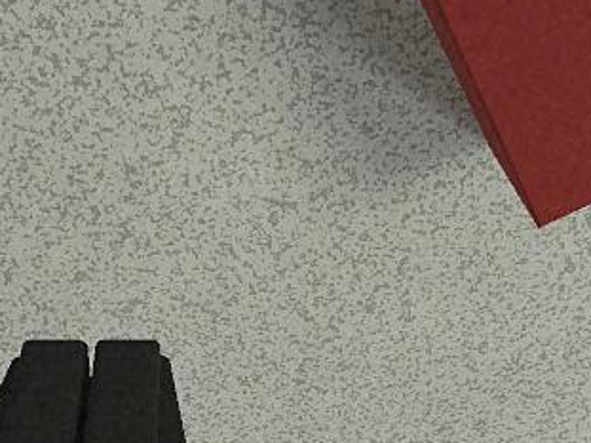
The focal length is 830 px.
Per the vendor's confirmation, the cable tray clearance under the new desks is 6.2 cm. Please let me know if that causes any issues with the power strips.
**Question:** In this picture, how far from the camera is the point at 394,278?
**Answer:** 26 cm

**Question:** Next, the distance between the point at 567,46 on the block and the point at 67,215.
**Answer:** 13.7 cm

